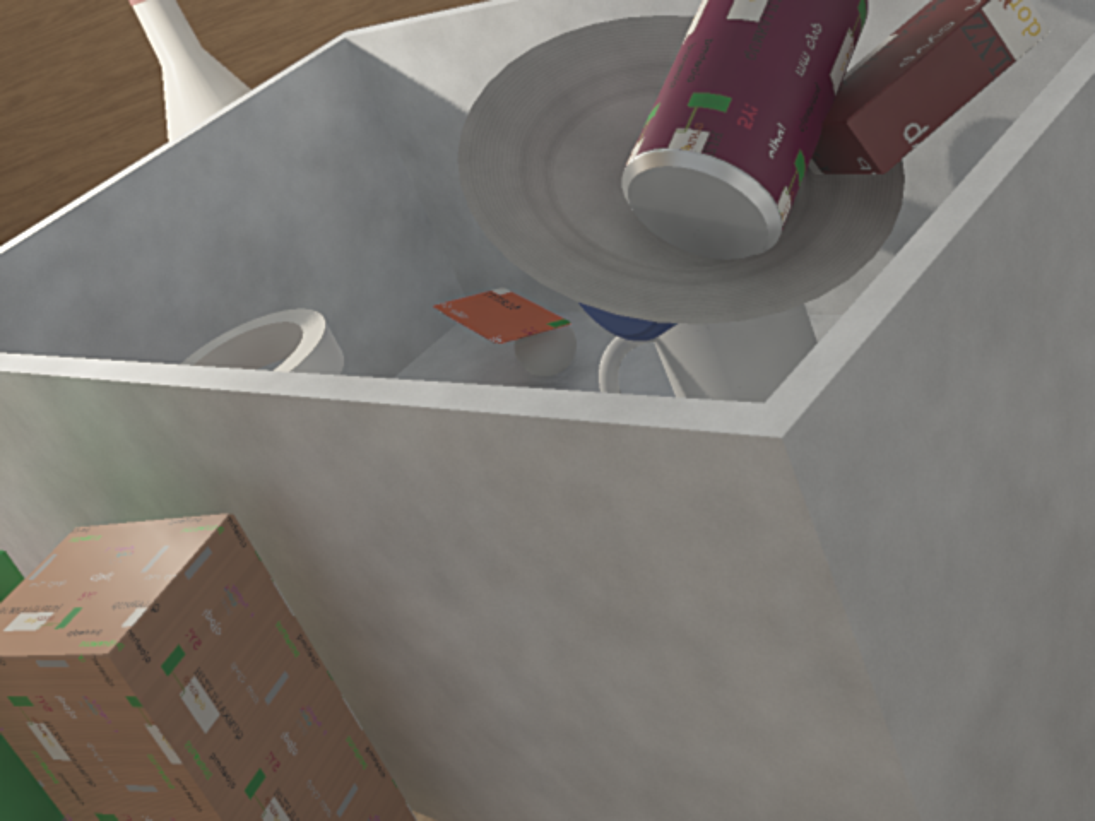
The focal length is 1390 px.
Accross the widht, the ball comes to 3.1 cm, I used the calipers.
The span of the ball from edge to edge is 3.1 cm.
